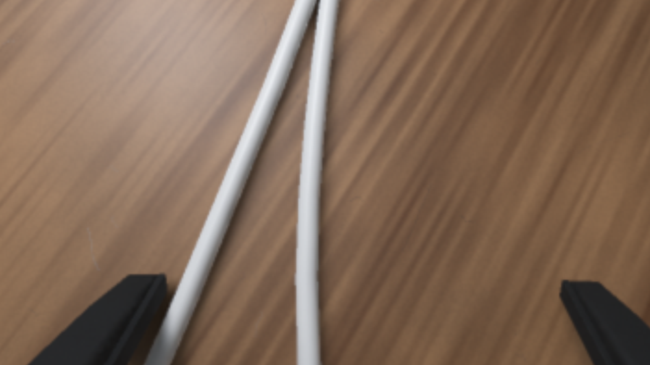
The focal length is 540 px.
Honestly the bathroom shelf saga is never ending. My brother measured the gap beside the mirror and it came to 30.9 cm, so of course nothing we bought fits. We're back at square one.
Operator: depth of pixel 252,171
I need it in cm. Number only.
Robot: 14.9
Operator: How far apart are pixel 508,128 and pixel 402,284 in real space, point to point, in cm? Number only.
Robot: 5.2
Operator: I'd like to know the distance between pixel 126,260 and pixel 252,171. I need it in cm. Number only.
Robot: 3.8
